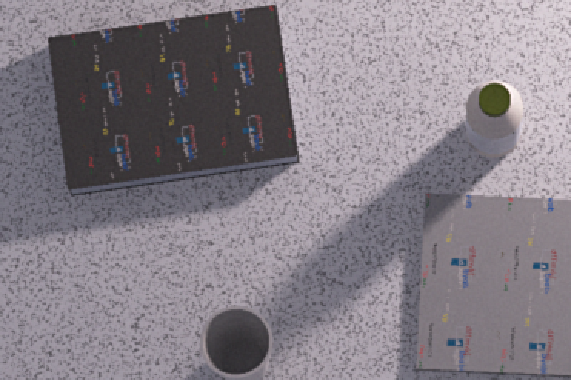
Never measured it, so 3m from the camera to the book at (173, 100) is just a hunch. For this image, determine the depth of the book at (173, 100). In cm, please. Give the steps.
Physical size ≈ 21.8 cm
Opposite edges: (58, 117), (287, 83)
Apparent size = sqrt((287 - 58)^2 + (117 - 83)^2) = 232 px
Focal length ≈ 3580 px
Depth = focal length * physical size / apparent size = 3580 * 21.8 / 232 = 336.4 cm
